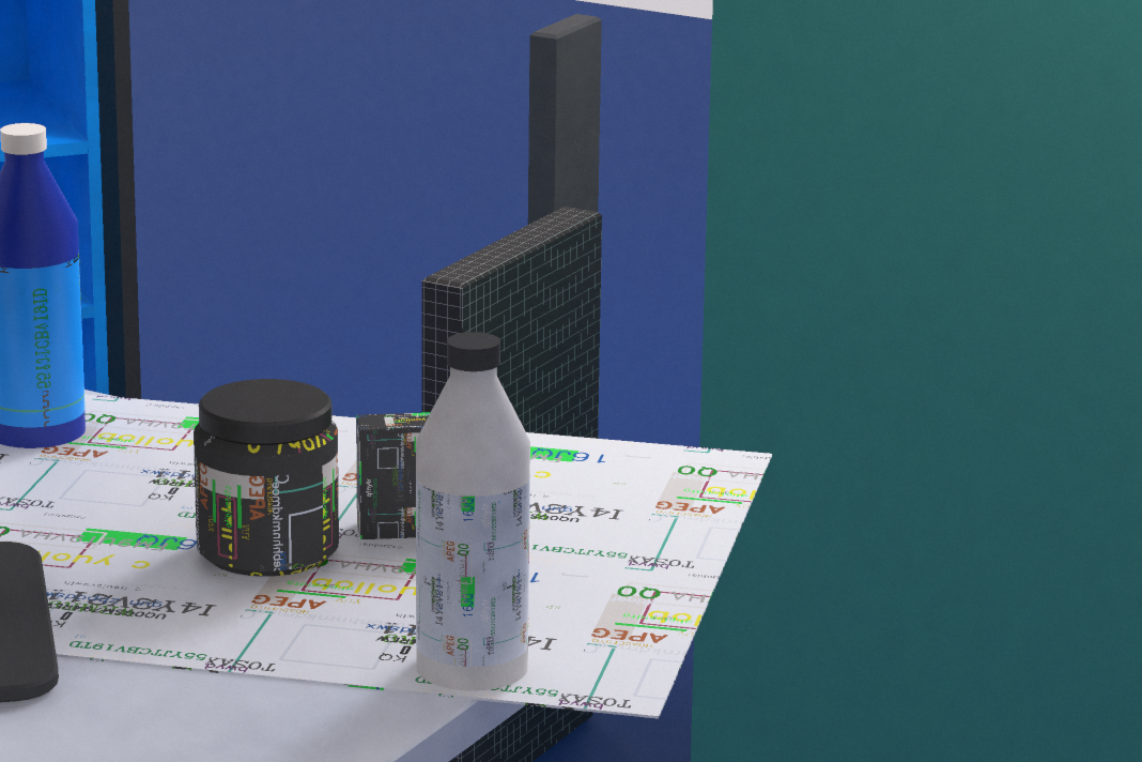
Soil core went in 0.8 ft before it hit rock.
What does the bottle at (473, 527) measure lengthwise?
approximately 0.7 ft

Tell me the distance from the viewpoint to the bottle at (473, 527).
approximately 6.4 ft

